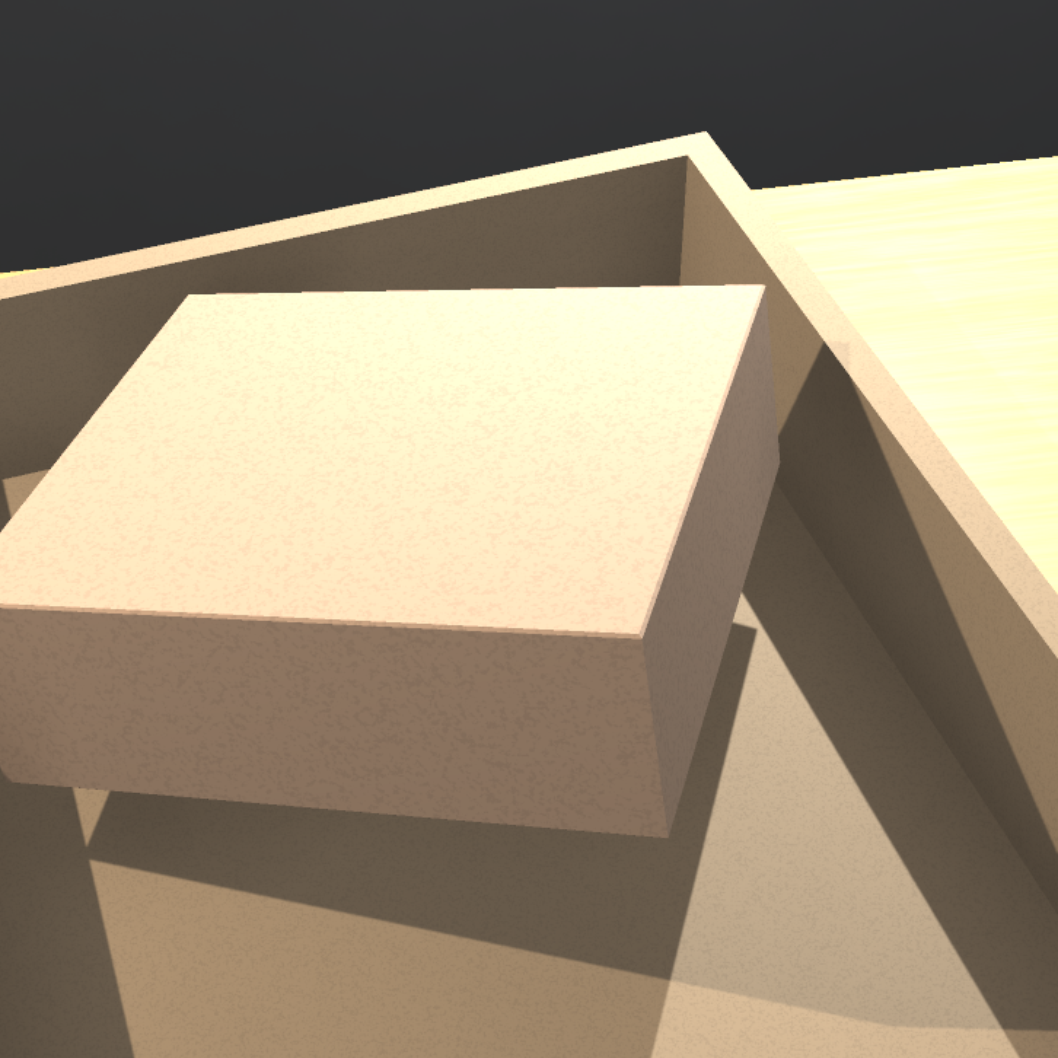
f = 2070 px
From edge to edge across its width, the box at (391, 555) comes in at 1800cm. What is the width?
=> 1800cm can't be right. It looks like about 19.7cm.
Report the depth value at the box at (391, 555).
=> roughly 50.4cm
